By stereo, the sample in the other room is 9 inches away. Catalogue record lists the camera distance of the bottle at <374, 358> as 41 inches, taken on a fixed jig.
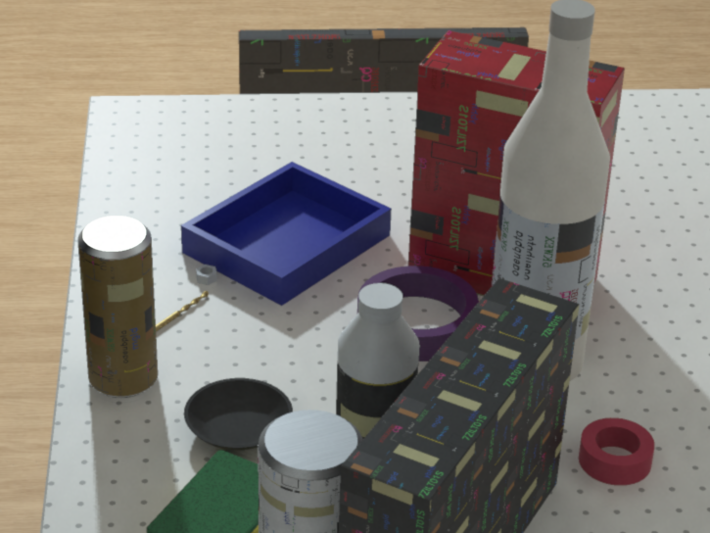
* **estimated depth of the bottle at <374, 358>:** 41 inches
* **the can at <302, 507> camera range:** 36.9 inches
